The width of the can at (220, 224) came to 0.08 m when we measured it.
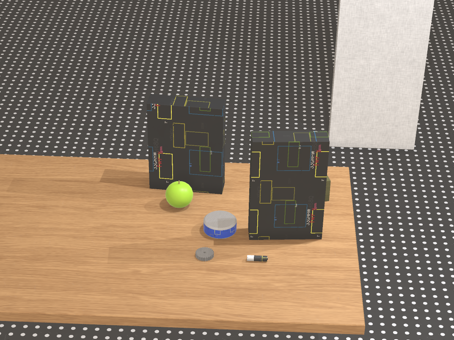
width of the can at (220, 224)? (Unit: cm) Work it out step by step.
Actual size ≈ 8.0 cm, as given
So the width is 8.0 cm.
